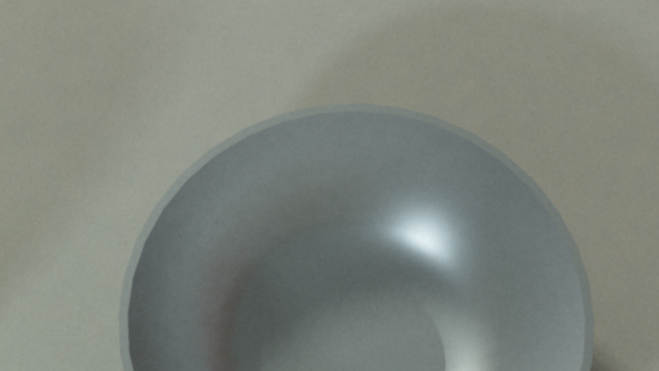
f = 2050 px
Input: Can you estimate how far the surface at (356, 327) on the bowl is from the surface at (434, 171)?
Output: 6.1 centimeters
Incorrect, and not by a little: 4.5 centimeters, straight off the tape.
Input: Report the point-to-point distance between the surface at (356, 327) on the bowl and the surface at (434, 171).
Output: 4.5 centimeters
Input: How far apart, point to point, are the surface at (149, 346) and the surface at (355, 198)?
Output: 6.9 centimeters
